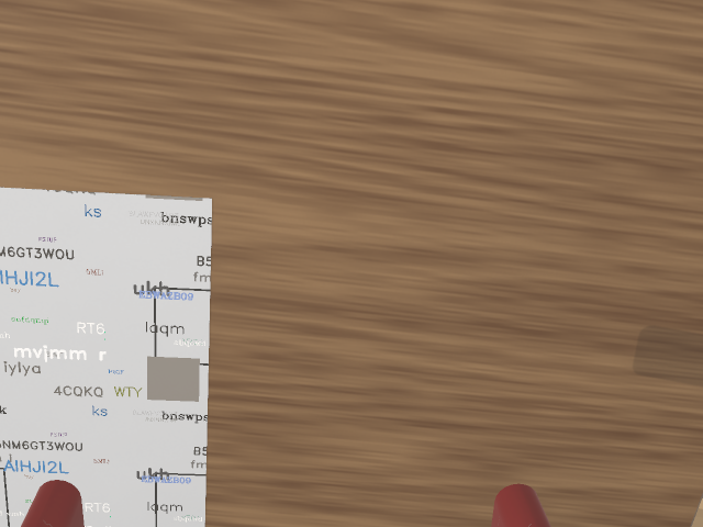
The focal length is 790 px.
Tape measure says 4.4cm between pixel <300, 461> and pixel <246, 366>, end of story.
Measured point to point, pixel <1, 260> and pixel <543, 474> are 20.8cm apart.
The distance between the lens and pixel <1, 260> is 25.1cm.
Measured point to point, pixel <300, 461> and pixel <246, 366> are 4.4cm apart.
